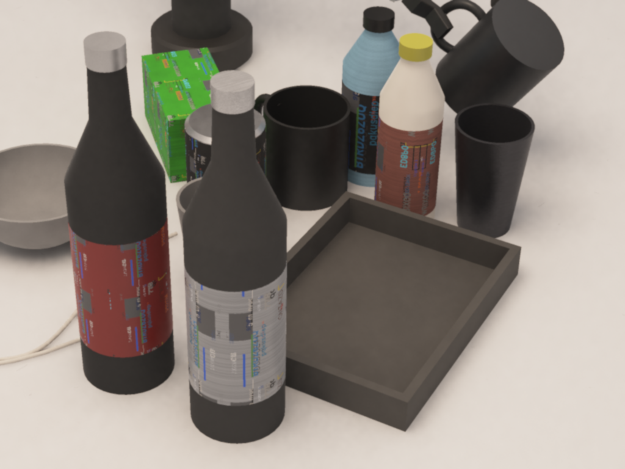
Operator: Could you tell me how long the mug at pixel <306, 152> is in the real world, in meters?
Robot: 0.12 meters
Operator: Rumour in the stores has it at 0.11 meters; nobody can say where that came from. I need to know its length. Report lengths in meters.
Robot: 0.12 meters
